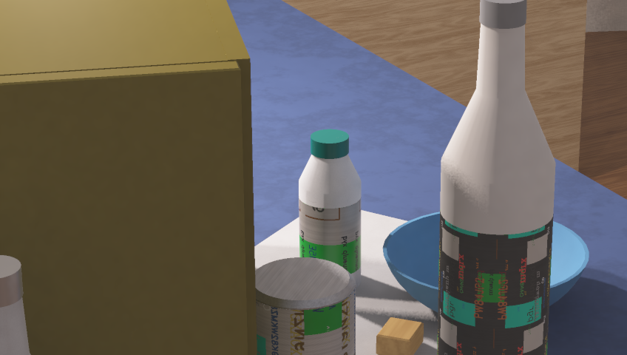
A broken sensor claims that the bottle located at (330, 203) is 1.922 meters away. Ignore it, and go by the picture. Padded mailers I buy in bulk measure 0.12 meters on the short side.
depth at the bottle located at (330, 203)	1.451 meters
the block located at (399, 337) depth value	1.377 meters
